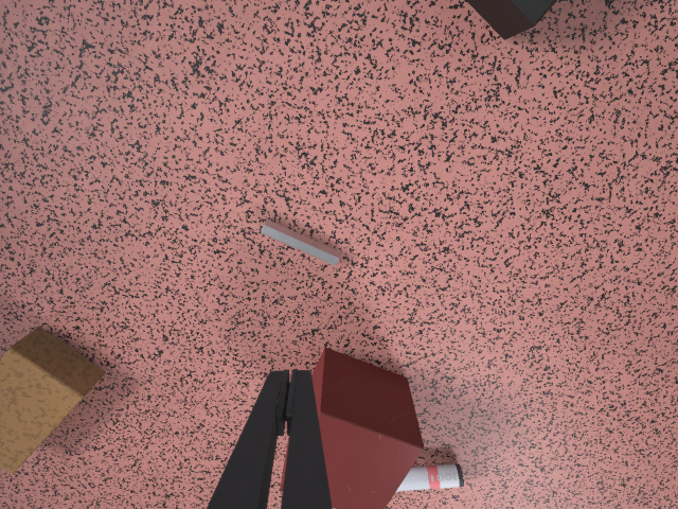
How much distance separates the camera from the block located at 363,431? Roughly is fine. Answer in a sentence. The camera sees the block located at 363,431 at a depth of 20 centimetres.
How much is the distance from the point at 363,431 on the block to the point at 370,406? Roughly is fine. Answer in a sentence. In the real scene, the point at 363,431 on the block and the point at 370,406 are separated by 2 centimetres, point to point.
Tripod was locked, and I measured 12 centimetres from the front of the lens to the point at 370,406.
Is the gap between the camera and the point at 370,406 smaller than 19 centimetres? Yes
